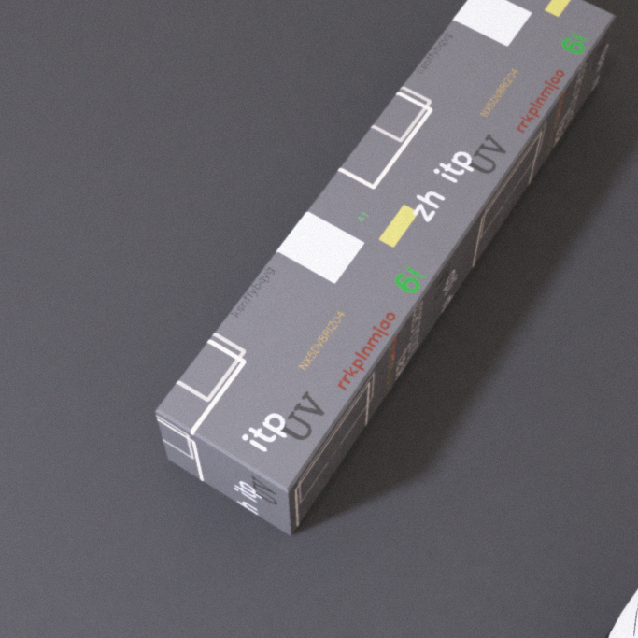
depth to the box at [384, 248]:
40.7 centimetres
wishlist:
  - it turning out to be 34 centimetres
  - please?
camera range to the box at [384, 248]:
40.7 centimetres
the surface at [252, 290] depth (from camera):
40.1 centimetres
